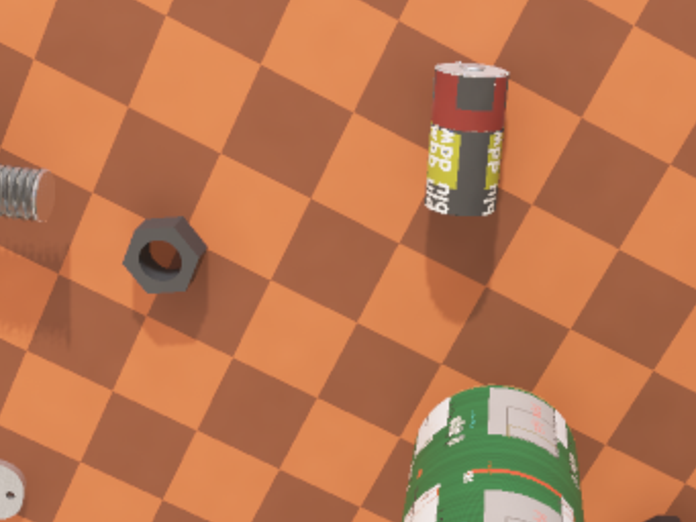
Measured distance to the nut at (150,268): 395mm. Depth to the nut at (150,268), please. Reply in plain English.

From what you told me, 395mm.

